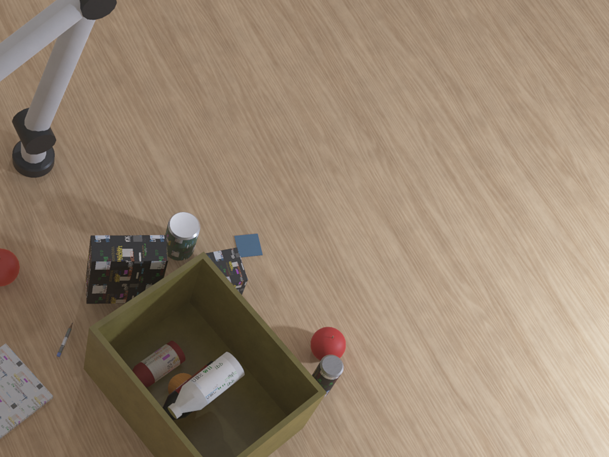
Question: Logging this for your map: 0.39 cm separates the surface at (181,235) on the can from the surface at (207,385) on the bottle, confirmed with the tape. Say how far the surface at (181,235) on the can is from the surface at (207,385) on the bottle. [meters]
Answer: I think there's been a mix-up: it looks like 0.39 metres, not 0.39 cm.

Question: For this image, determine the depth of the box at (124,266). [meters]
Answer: 2.32 metres

